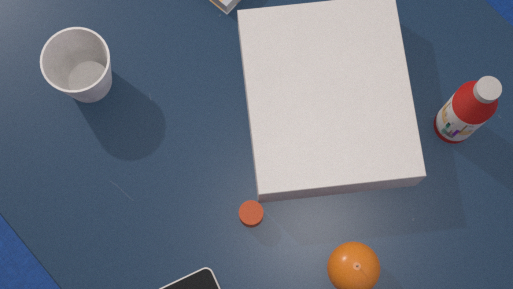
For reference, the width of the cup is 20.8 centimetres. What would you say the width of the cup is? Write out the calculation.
Physical span = 20.8 cm (as stated)
Answer: 20.8 cm
